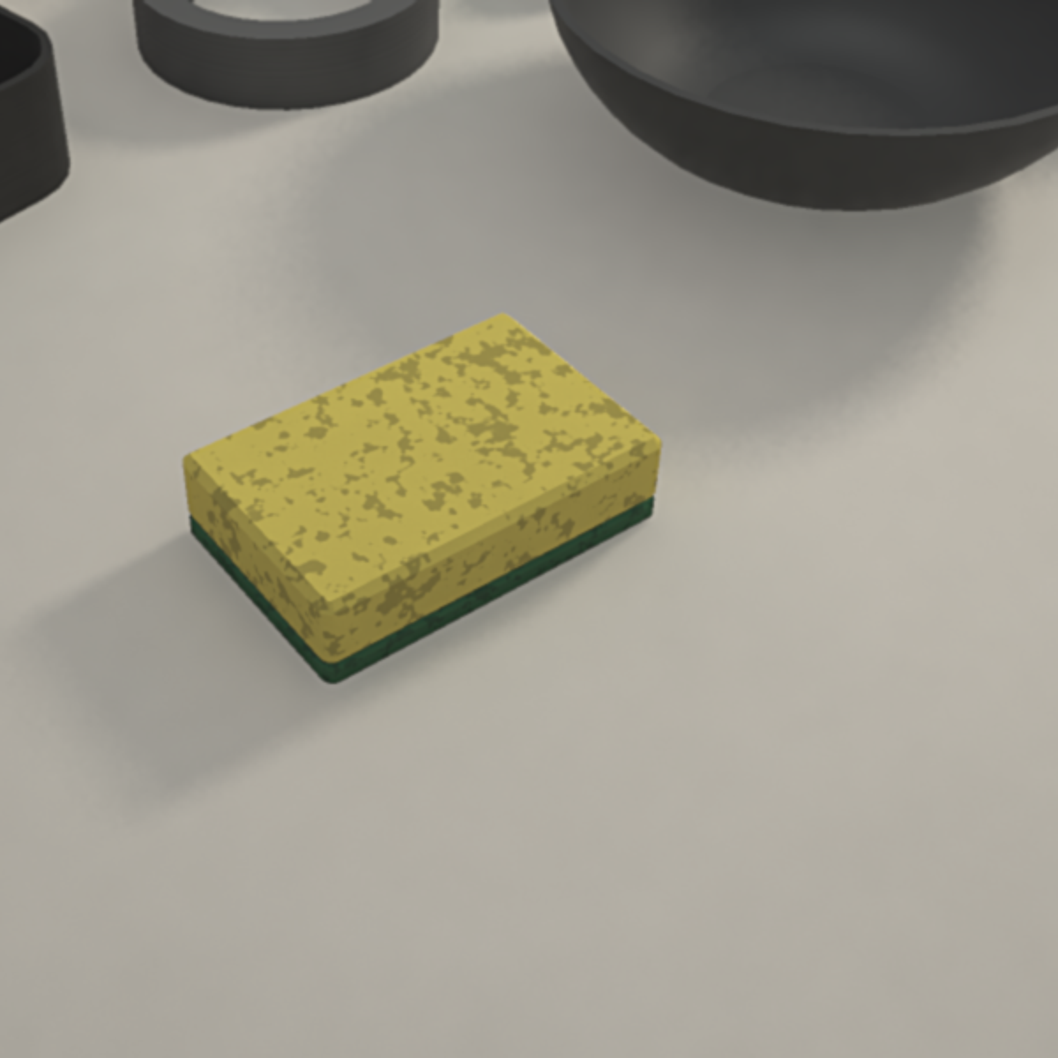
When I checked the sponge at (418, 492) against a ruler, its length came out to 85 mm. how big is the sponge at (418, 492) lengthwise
85 mm
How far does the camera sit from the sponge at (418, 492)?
346 mm
